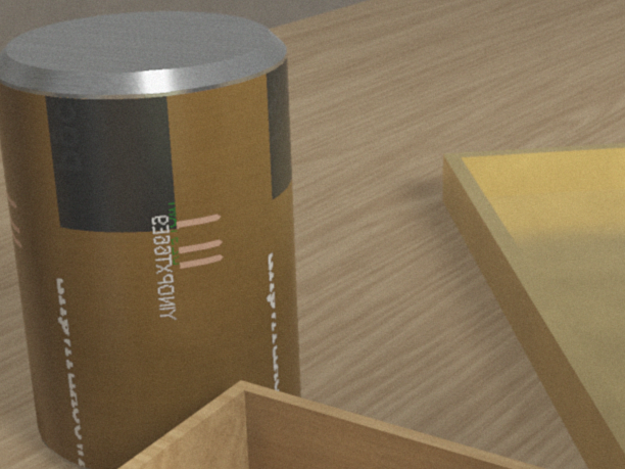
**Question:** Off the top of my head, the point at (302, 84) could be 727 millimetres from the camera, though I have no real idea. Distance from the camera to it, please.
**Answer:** 689 millimetres.

